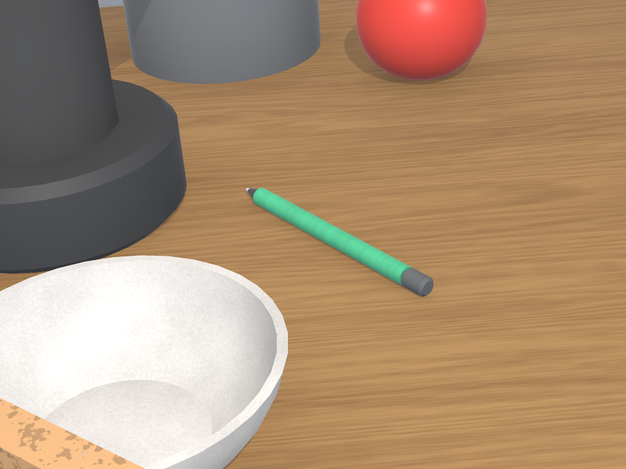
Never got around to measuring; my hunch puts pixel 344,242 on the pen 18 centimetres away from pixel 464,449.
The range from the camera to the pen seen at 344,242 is 37 centimetres.
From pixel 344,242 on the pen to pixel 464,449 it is 11 centimetres.
